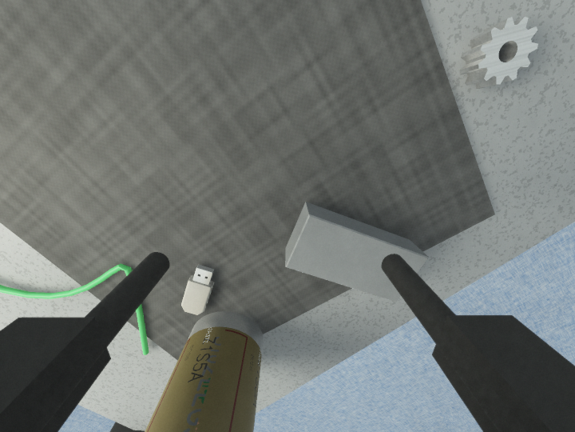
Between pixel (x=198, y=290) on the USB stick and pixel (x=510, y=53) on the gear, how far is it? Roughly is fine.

23 cm.

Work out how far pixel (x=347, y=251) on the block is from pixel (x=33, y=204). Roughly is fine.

20 cm.

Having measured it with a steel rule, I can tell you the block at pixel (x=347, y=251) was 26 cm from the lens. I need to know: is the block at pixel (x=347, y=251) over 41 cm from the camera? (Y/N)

N.

